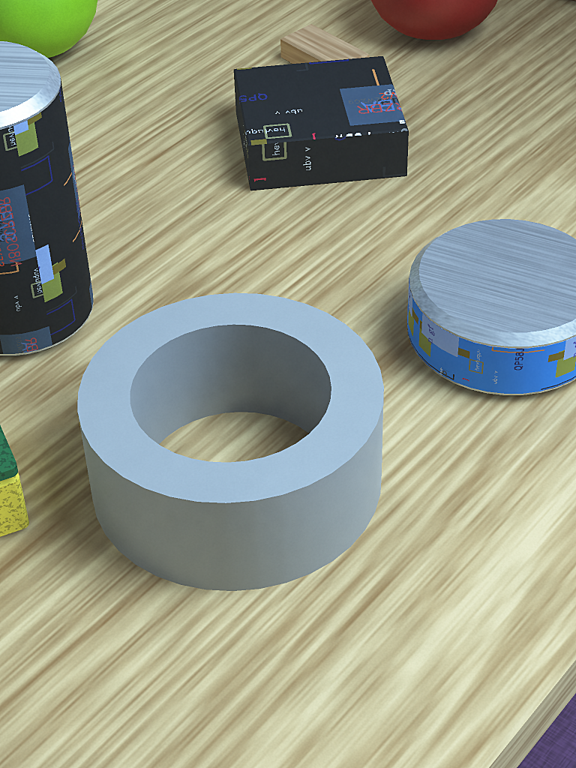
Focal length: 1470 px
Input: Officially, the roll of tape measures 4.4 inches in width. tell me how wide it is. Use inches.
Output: 4.4 inches.
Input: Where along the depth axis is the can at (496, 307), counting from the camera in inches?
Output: 24 inches.
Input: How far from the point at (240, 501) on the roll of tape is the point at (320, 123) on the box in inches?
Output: 10.8 inches.
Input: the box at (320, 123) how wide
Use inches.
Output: 3.2 inches.
